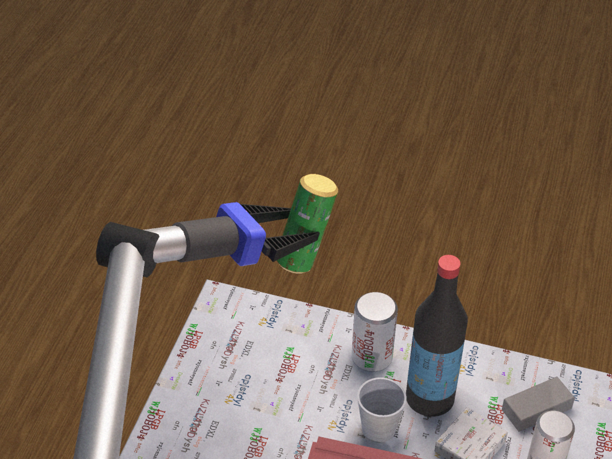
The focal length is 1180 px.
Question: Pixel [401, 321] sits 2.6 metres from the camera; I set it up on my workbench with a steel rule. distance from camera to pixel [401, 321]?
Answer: 2.6 metres.

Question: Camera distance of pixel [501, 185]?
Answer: 2.92 metres.

